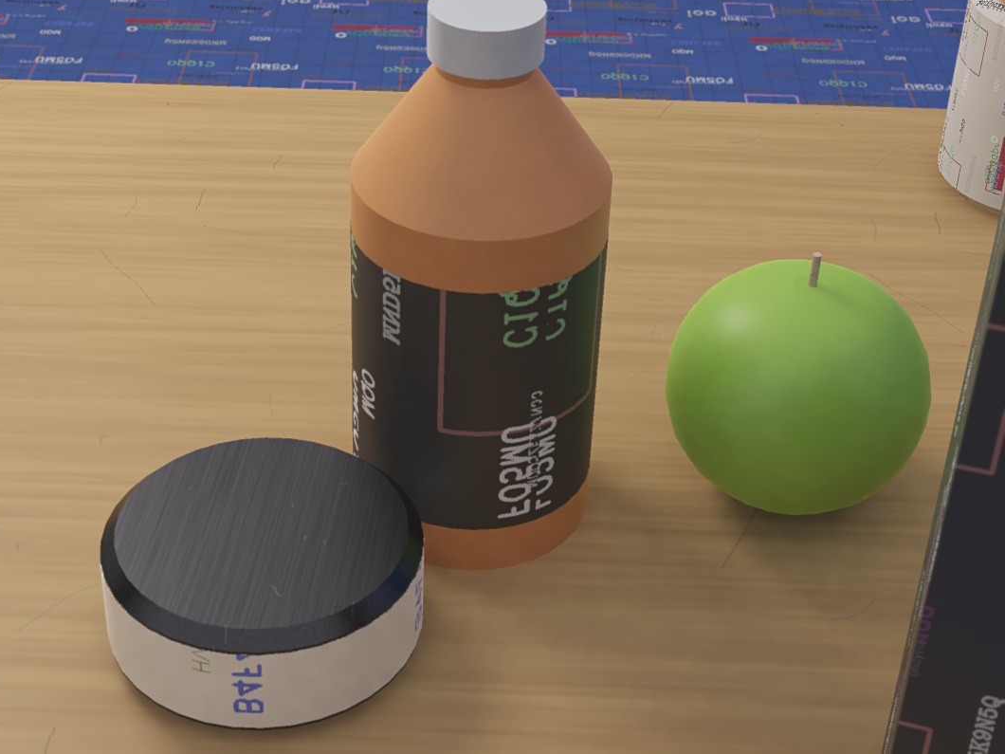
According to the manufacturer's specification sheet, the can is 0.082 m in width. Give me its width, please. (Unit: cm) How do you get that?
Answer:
Physical size ≈ 8.2 cm (given)
So the width is 8.2 cm.
